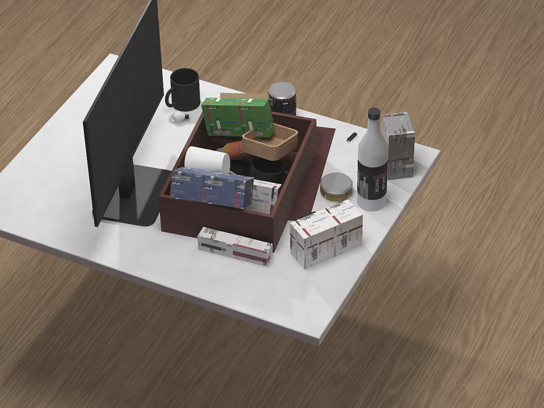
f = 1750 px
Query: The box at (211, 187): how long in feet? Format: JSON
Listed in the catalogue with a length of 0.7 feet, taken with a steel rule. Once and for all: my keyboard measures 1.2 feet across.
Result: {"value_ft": 0.7}
